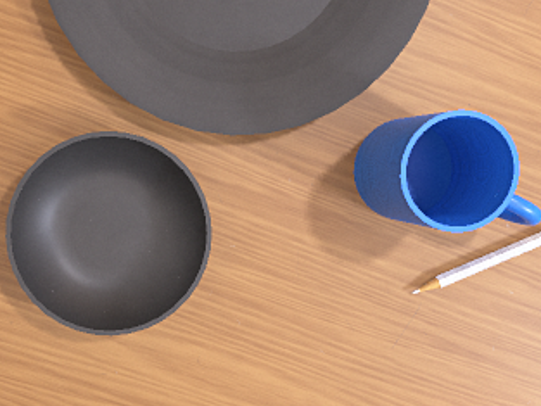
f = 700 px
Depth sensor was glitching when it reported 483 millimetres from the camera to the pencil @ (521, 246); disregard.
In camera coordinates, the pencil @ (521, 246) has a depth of 489 millimetres.
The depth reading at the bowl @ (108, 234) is 434 millimetres.
